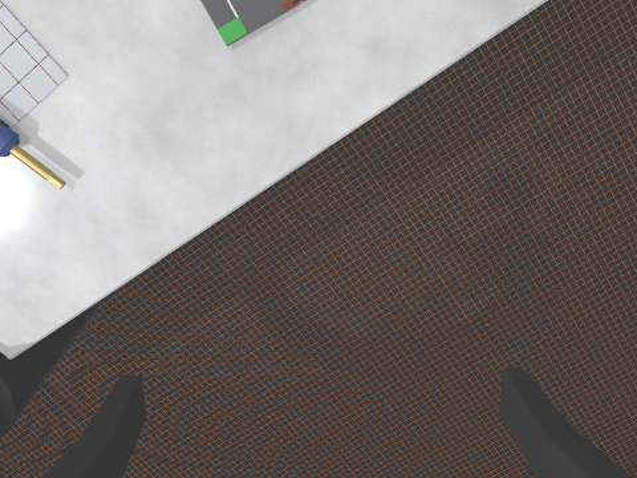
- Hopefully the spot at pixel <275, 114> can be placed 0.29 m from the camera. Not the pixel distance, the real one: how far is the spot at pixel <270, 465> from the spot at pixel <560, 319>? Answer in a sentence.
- The straight-line distance between the spot at pixel <270, 465> and the spot at pixel <560, 319> is 0.877 m.
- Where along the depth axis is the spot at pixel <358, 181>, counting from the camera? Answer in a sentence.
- The camera is separated from the spot at pixel <358, 181> by 1.374 m.
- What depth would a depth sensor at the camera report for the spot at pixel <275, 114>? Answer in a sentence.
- Seen from the camera, the spot at pixel <275, 114> lies at a depth of 0.386 m.
